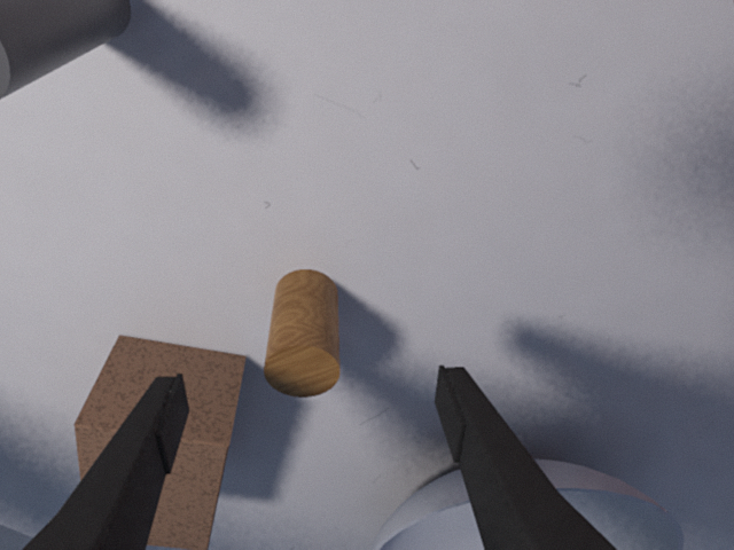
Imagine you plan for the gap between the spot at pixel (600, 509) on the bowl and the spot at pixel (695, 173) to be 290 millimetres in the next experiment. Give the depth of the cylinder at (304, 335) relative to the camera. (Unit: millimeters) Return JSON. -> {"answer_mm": 180}
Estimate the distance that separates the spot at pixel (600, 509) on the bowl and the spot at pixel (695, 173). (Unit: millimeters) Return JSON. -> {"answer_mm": 241}
